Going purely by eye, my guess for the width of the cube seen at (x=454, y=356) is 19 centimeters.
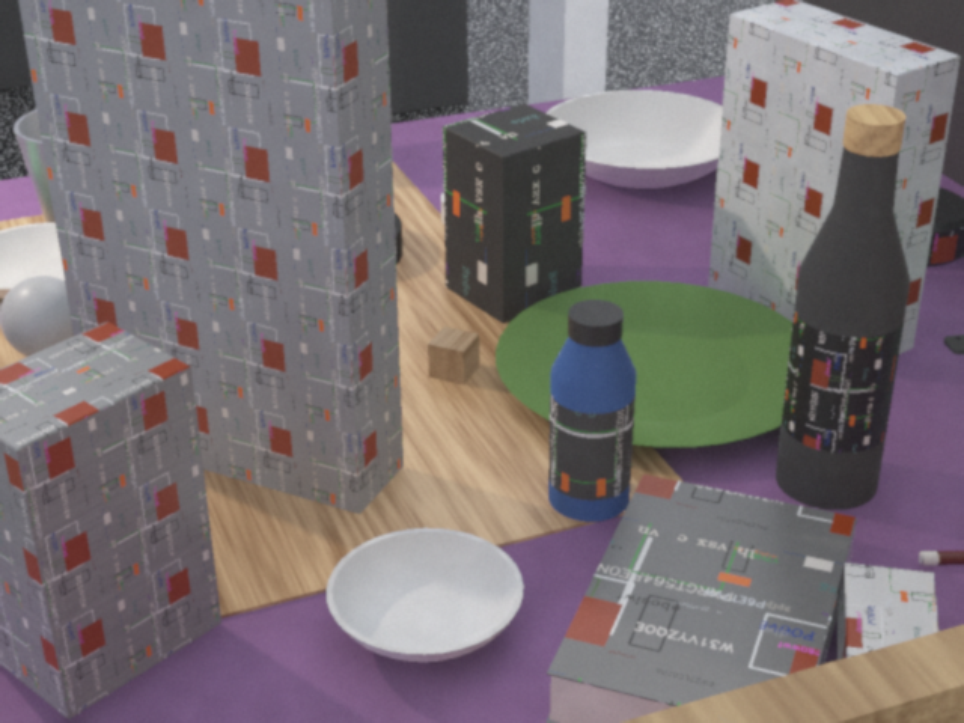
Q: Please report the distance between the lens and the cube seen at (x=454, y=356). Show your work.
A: Actual size ≈ 3.3 cm
Endpoints: (428, 356), (478, 356)
Size in pixels = 478 - 428 = 50 px
Focal length ≈ 1510 px
Depth = focal length × actual size / size in pixels = 1510 × 3.3 / 50 = 99.7 cm
